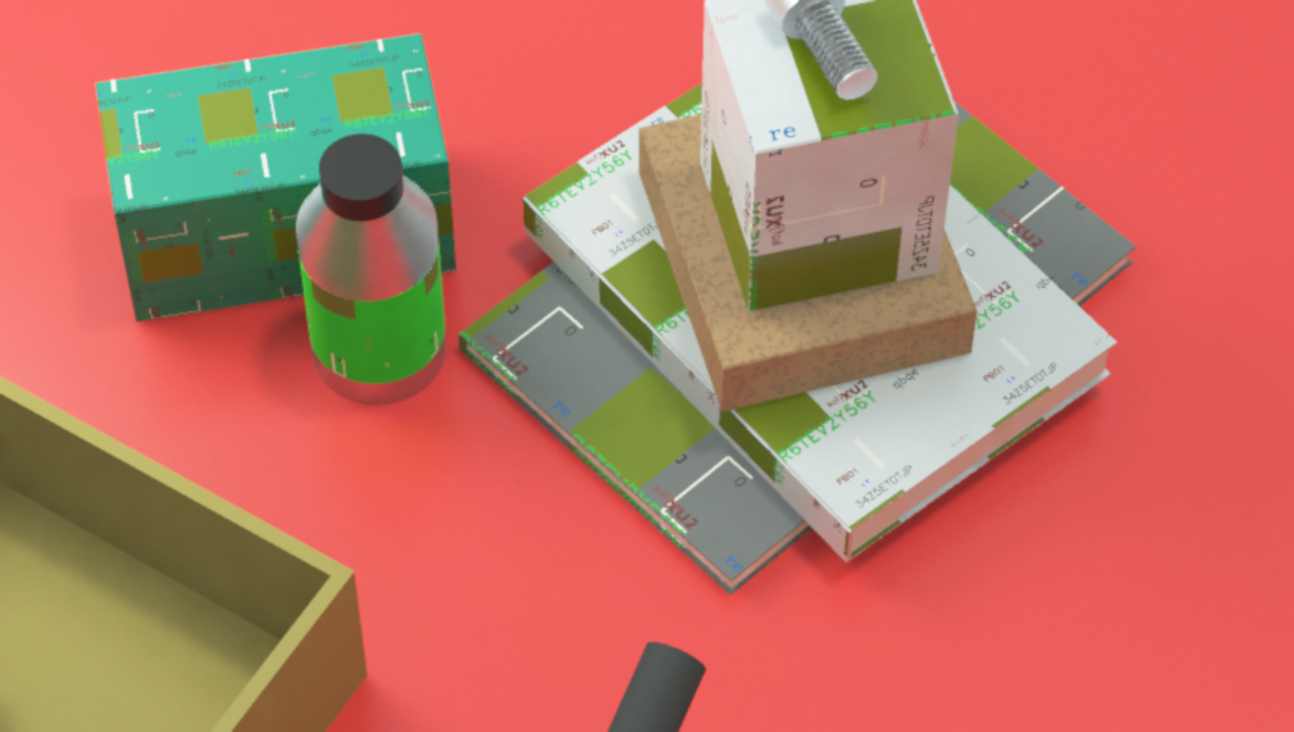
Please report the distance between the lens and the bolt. The camera is separated from the bolt by 1.24 m.
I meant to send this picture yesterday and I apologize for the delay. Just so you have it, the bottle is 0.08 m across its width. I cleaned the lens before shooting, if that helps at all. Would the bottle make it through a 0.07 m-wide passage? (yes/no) no
